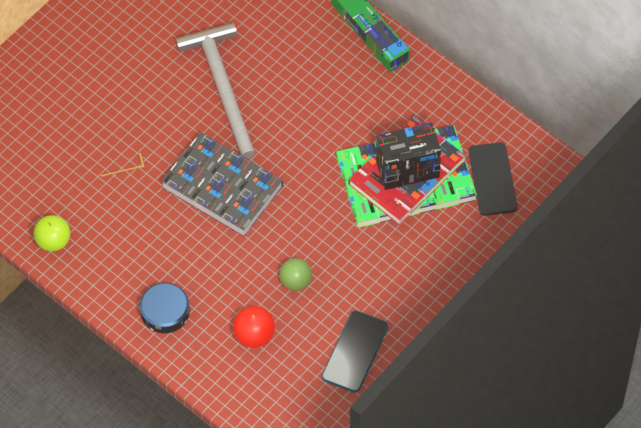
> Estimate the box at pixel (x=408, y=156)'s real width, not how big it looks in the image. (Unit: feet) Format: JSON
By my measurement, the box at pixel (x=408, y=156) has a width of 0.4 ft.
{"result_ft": 0.4}
